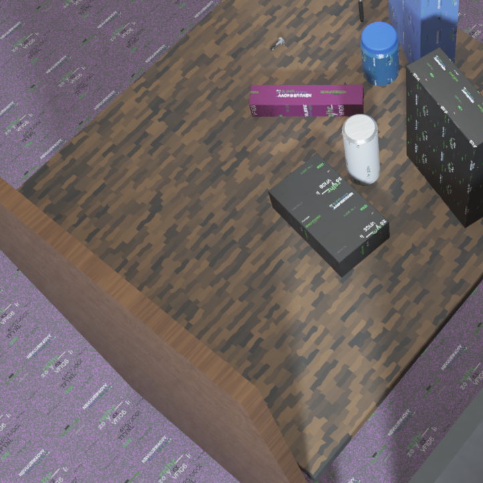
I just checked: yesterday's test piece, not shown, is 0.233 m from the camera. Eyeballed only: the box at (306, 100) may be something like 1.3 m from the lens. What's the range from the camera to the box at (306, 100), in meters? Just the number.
1.5

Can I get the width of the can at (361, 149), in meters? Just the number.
0.05

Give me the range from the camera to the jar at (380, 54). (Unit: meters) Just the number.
1.46

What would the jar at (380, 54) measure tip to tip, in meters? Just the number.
0.11

